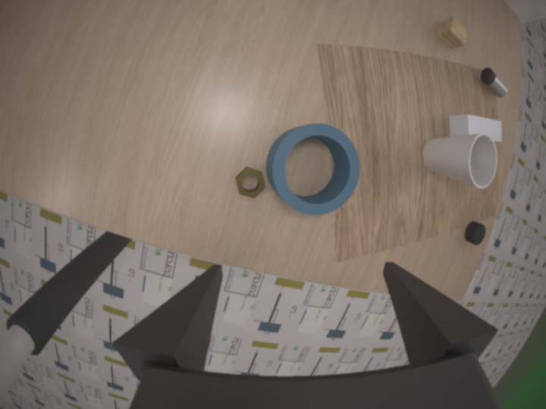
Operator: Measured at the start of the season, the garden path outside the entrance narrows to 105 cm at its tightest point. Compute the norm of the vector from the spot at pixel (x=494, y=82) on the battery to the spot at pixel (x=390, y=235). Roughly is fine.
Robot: 36 cm
